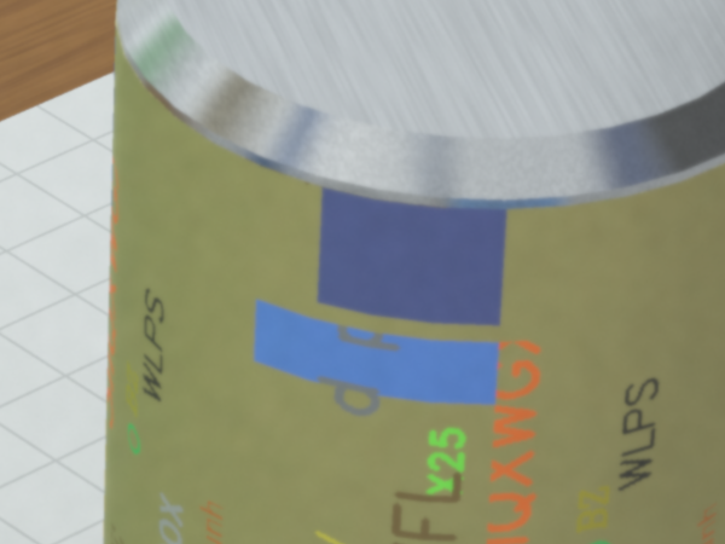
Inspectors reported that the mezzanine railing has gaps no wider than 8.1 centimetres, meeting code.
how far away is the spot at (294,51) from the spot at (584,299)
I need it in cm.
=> 3.5
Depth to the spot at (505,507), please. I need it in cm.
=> 62.2
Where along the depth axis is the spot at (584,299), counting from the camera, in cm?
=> 61.2
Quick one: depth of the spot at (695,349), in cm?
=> 62.2
